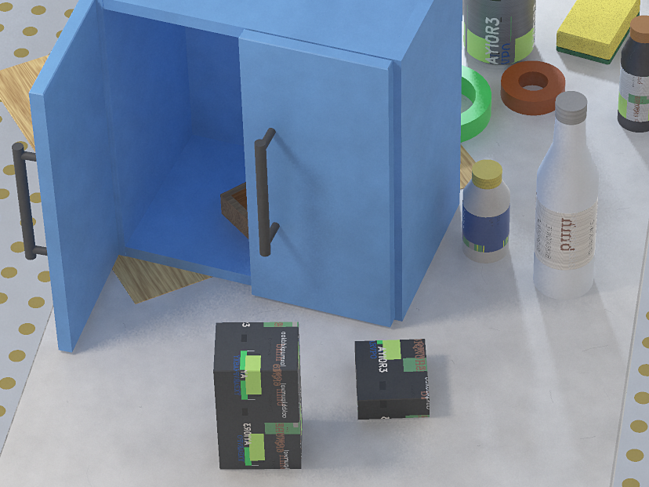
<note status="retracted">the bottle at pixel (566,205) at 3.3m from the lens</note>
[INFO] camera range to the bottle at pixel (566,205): 2.8m
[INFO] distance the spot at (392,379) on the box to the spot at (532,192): 0.3m
